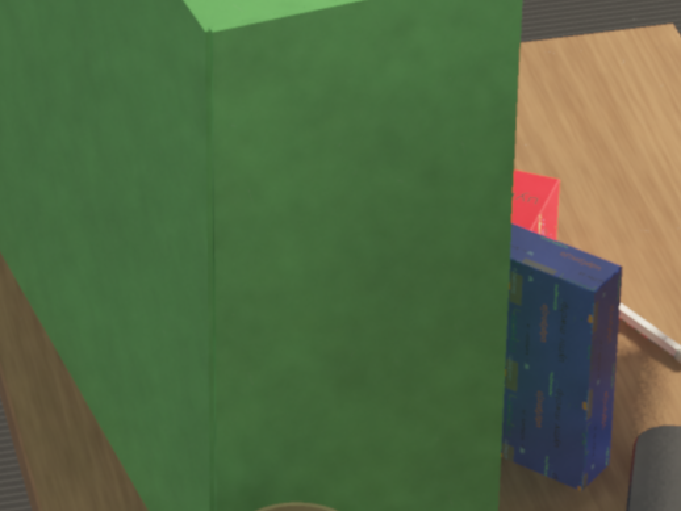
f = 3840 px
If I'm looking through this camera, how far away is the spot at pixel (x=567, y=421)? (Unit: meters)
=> 2.57 m
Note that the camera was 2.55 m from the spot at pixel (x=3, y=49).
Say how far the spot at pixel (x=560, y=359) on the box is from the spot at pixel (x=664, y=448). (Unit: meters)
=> 0.12 m
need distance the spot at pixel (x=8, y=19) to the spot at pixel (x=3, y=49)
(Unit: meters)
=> 0.04 m
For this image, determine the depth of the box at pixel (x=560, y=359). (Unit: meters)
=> 2.43 m
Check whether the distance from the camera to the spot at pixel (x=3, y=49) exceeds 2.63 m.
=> No
